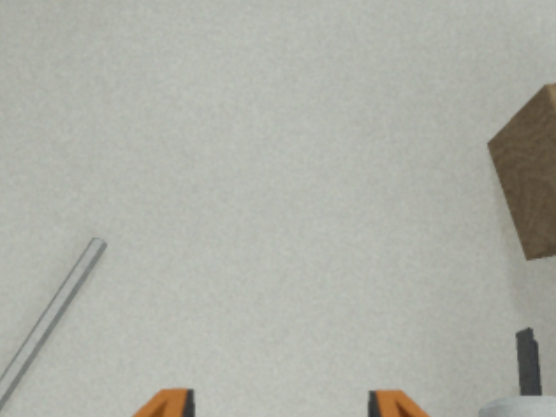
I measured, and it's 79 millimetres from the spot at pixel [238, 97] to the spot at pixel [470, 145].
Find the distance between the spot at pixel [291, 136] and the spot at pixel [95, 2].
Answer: About 80 millimetres
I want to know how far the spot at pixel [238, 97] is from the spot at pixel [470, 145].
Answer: 79 millimetres
